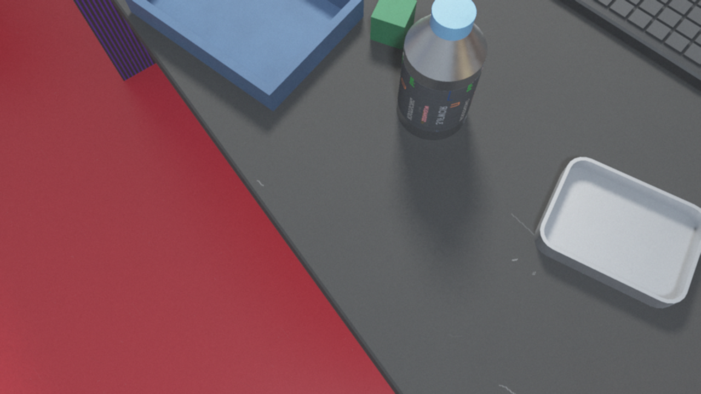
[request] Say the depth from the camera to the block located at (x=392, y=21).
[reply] 52.5 cm
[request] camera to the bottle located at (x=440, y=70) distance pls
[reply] 42.9 cm
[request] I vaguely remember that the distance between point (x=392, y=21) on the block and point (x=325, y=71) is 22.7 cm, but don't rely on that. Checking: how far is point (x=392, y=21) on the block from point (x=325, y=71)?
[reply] 7.3 cm
